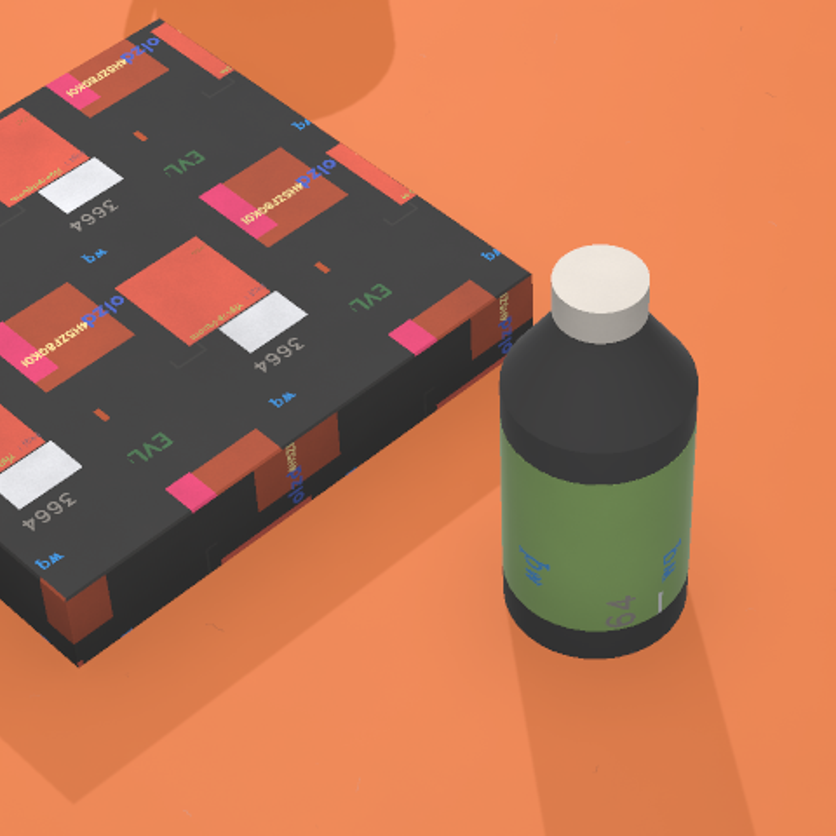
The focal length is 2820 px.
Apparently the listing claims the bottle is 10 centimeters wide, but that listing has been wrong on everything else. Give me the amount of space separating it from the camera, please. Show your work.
Actual size ≈ 6.1 cm
Opposite edges: (500, 451), (694, 451)
Apparent size = 694 − 500 = 194 px
Distance = focal length × actual size / apparent size = 2820 × 6.1 / 194 = 88.7 cm
